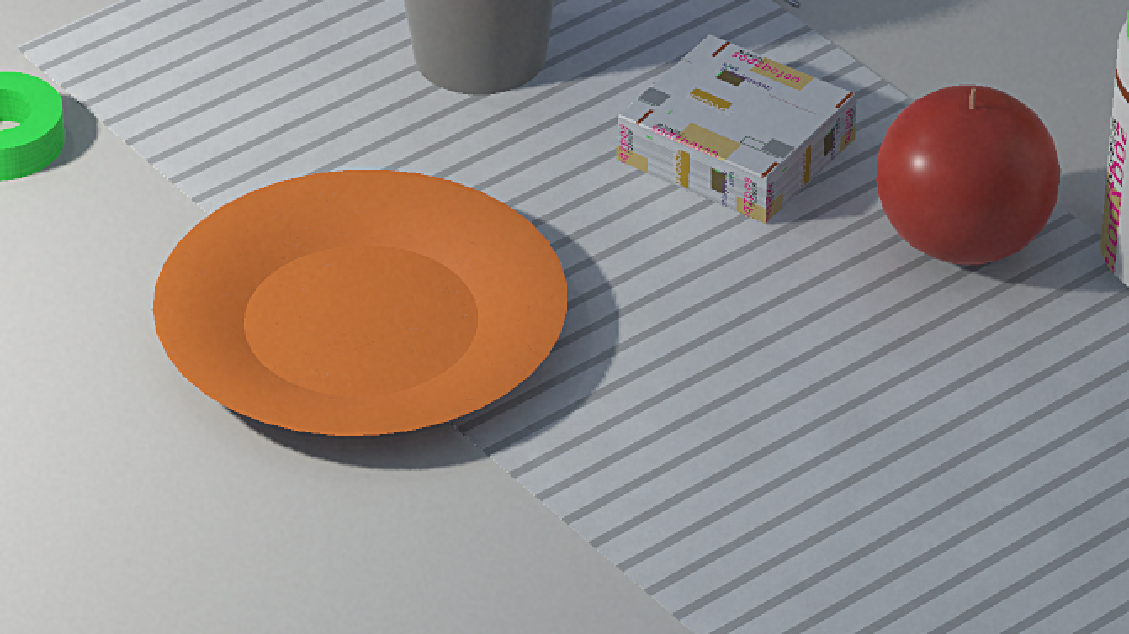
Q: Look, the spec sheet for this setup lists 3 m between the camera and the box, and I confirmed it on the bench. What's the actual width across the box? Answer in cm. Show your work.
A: Distance from the camera ~ 300.0 cm, as given
Endpoints: (648, 89), (824, 165)
Span in the image = sqrt((824 - 648)**2 + (165 - 89)**2) = 192 px
Focal length ~ 4680 px
True span = distance from the camera * span in the image / focal length = 300.0 * 192 / 4680 = 12.3 cm
